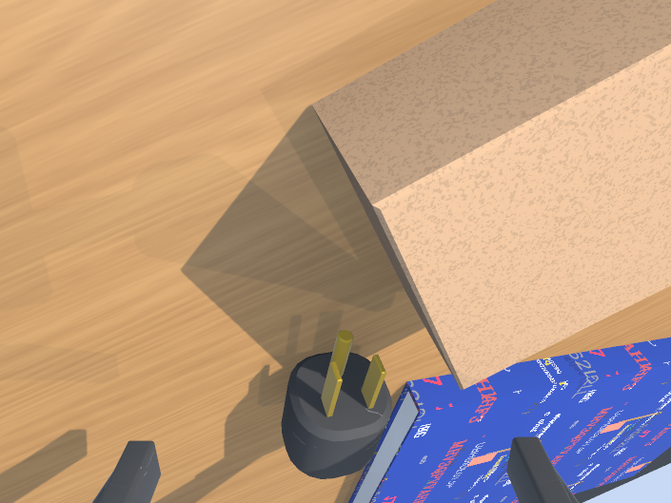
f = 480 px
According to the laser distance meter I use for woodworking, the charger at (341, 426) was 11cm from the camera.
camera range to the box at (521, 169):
6cm
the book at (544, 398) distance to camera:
17cm
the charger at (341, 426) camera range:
11cm
